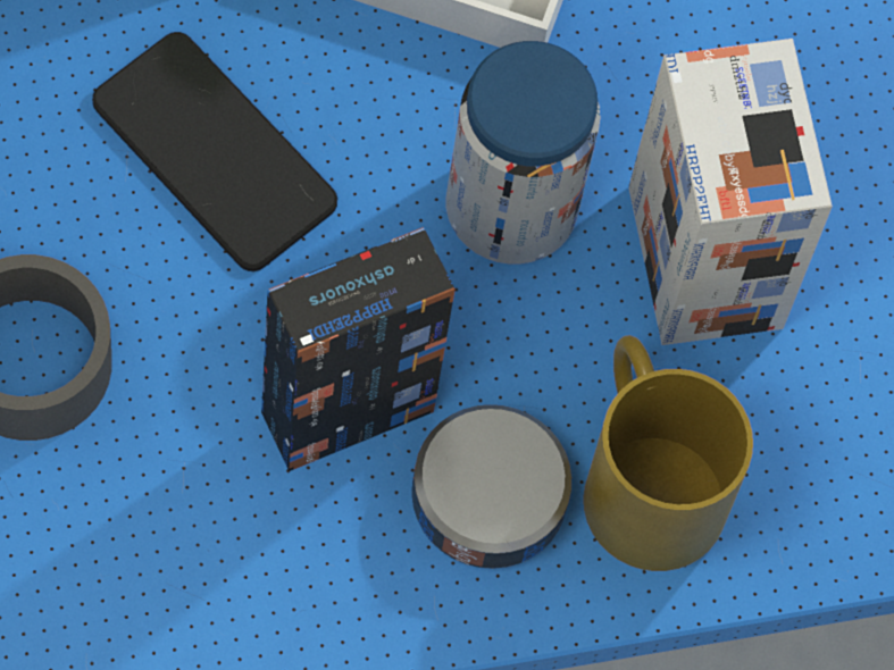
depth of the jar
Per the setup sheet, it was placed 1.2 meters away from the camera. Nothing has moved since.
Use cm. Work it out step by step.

Distance: about 120.0 cm (as stated)
Answer: 120.0 cm
